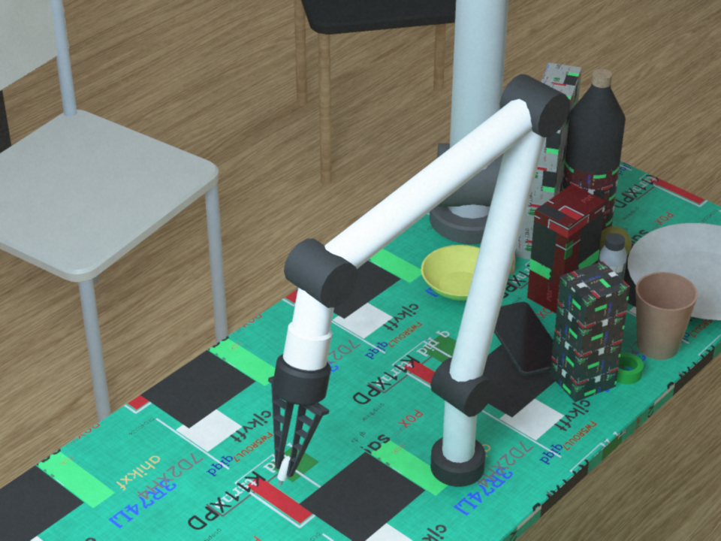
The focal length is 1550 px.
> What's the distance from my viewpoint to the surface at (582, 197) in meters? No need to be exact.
Approximately 2.4 meters.
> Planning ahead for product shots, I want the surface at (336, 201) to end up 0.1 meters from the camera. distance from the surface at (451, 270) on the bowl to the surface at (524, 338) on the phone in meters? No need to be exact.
Approximately 0.2 meters.
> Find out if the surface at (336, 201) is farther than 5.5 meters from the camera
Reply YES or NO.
NO.
